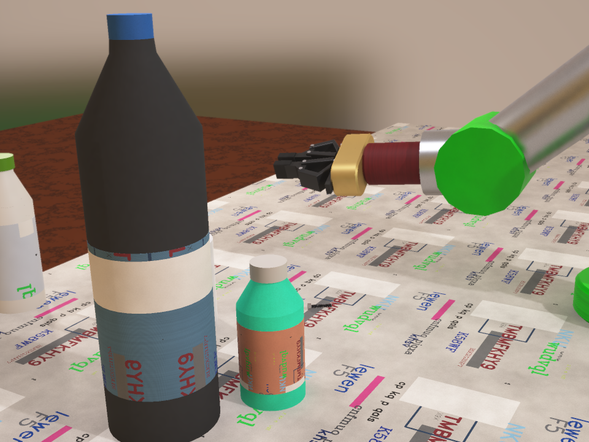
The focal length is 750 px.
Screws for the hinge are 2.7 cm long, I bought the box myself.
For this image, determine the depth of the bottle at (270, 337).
58.6 cm

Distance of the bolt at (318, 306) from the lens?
79 cm

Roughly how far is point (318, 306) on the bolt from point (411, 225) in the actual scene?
30.6 cm

